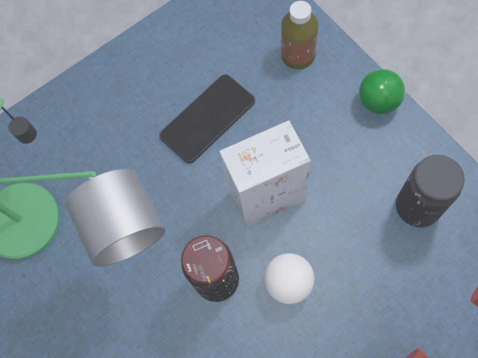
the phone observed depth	90.8 cm.
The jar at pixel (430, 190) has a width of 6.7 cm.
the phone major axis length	15.8 cm.
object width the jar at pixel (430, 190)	6.7 cm.
